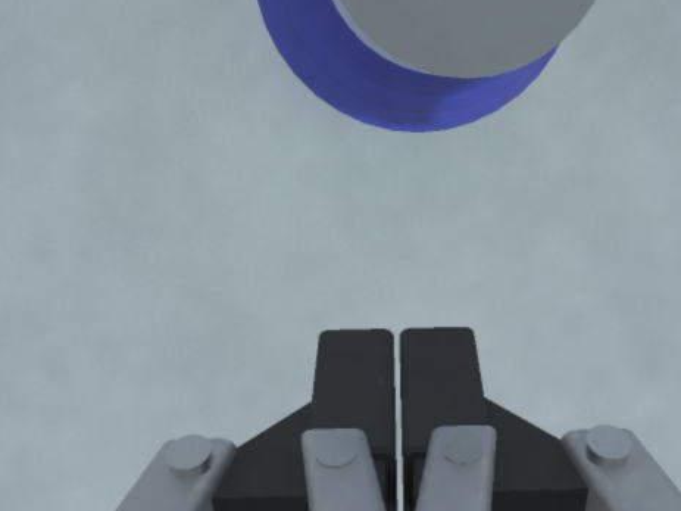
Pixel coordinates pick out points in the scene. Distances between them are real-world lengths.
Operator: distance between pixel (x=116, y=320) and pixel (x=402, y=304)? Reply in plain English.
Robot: It's about 3 inches.
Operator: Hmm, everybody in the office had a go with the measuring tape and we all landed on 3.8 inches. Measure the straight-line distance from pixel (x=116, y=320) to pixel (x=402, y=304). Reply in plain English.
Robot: Using the given value, 3.8 inches.
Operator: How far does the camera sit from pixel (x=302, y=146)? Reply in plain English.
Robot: Depth: 9.6 inches.
